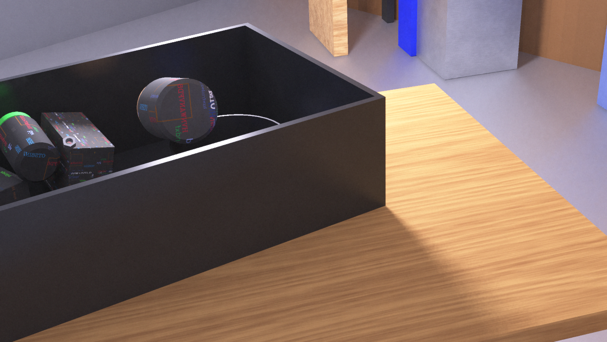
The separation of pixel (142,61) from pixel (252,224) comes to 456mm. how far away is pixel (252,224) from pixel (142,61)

456mm

